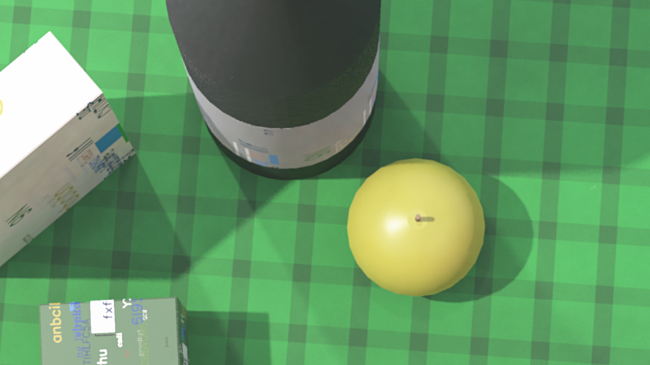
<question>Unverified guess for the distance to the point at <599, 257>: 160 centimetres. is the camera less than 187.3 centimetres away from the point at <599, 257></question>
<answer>Yes</answer>
